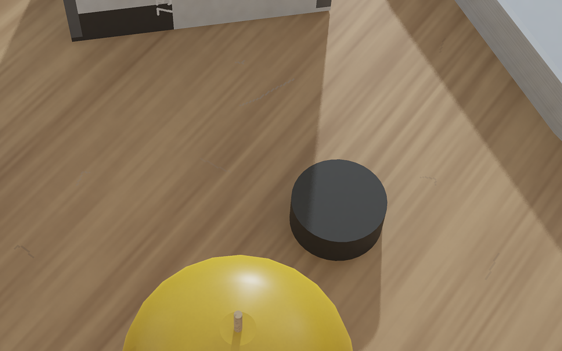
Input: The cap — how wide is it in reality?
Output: about 3.7cm
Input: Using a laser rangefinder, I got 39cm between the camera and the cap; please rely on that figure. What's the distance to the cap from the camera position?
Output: 39cm
